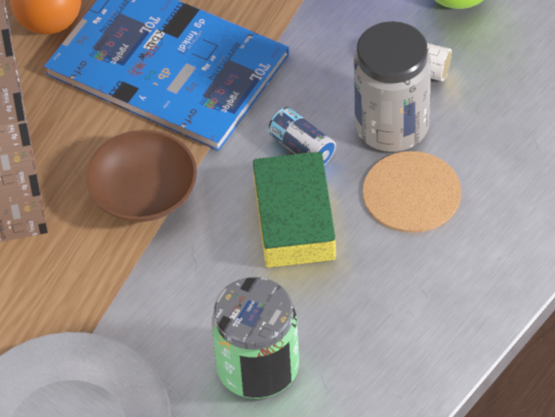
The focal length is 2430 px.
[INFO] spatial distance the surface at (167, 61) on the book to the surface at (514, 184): 0.4 m
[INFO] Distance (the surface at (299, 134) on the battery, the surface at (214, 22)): 0.2 m
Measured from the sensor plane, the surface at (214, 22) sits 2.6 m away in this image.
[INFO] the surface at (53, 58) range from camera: 2.6 m
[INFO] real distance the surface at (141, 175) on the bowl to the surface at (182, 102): 0.1 m
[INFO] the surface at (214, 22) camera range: 2.6 m
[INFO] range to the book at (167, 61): 2.6 m
